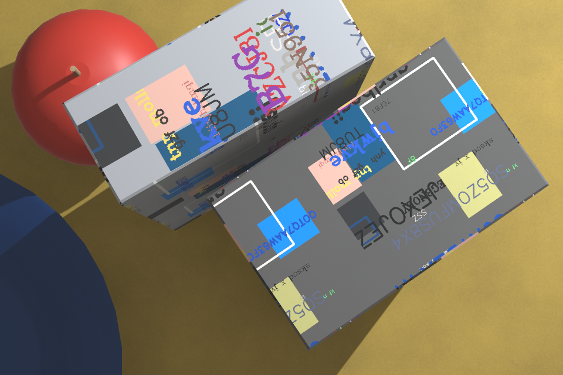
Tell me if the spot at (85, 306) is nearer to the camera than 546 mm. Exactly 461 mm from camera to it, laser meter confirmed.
Yes
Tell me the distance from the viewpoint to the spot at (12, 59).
Roughly 490 mm
